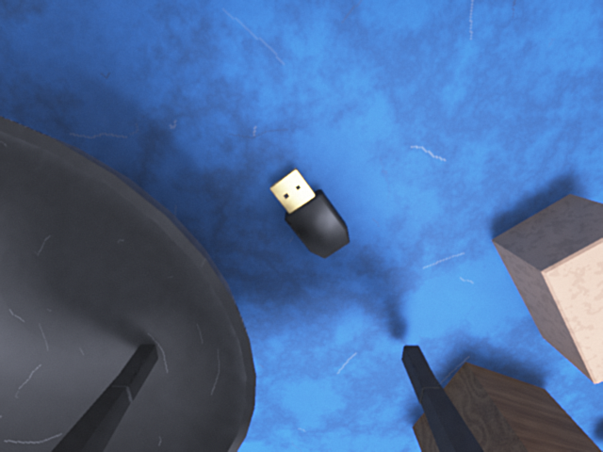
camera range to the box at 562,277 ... 0.097 meters
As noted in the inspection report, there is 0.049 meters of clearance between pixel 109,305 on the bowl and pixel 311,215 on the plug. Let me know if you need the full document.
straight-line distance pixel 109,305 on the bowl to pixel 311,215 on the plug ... 0.049 meters
